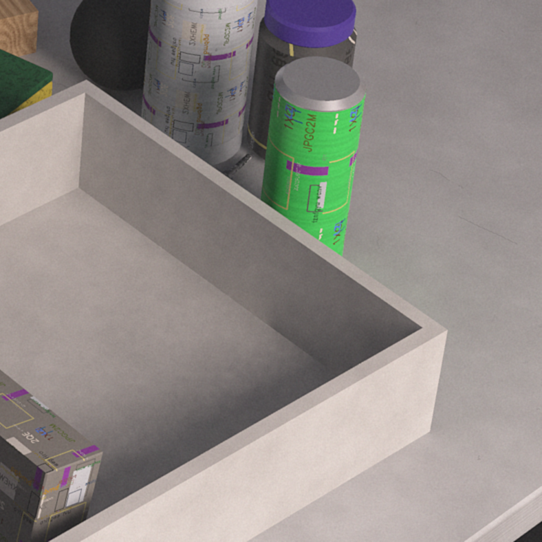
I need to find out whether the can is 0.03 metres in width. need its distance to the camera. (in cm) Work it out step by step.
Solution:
Actual span: about 5.2 cm
Endpoints: (267, 147), (355, 159)
Span in the image = sqrt((355 - 267)^2 + (159 - 147)^2) = 89 px
Focal length: about 2880 px
Depth = focal length * actual span / span in the image = 2880 * 5.2 / 89 = 168.3 cm
